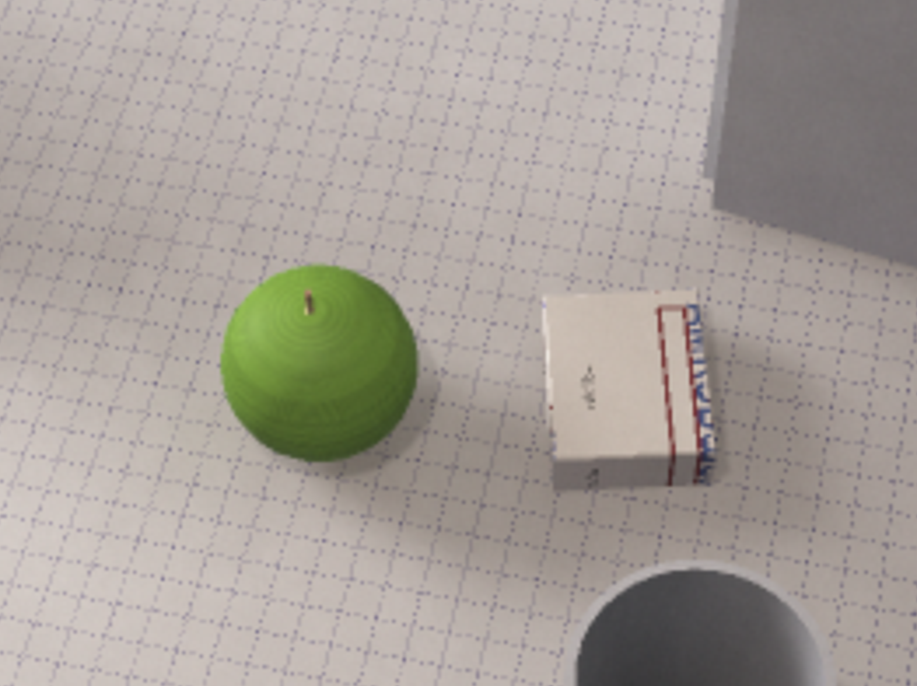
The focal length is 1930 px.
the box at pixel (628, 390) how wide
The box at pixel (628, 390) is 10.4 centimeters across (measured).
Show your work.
Physical size ≈ 10.4 cm (given)
No estimate is needed, so the answer is 10.4 cm.
